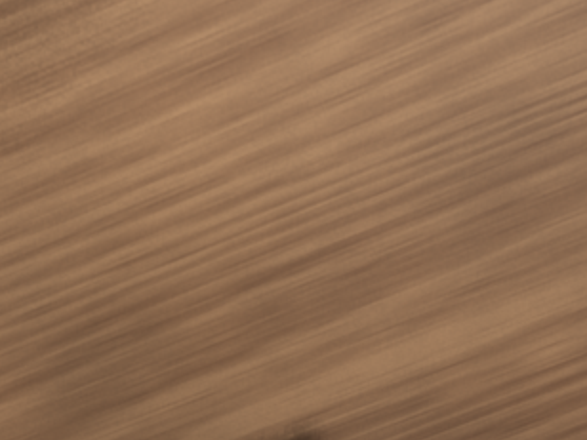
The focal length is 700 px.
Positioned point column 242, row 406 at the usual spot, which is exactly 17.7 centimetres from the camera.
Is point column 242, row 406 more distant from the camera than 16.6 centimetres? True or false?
True

